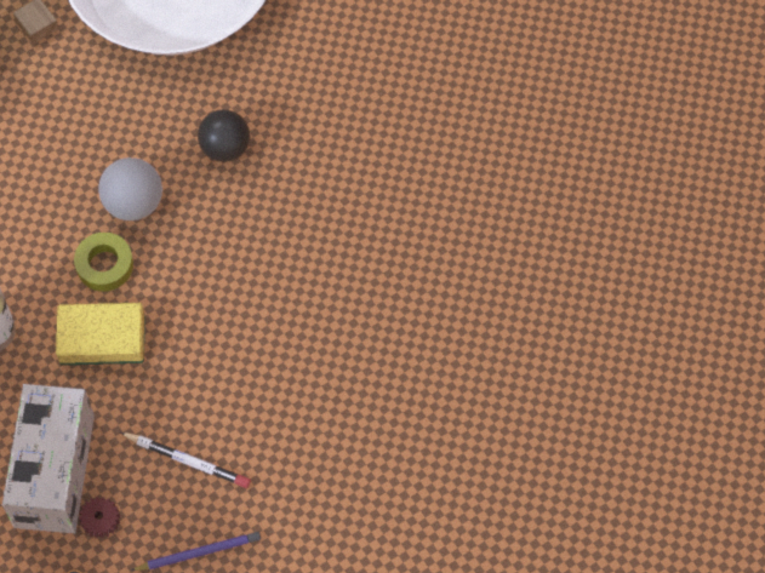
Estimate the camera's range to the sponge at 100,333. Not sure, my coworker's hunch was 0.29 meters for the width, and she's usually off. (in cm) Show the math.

Actual size ≈ 6.2 cm
Endpoints: (99, 304), (101, 364)
Apparent size = √((101 - 99)² + (364 - 304)²) = 60 px
Focal length ≈ 2180 px
Distance = focal length · actual size / apparent size = 2180 · 6.2 / 60 = 225.3 cm
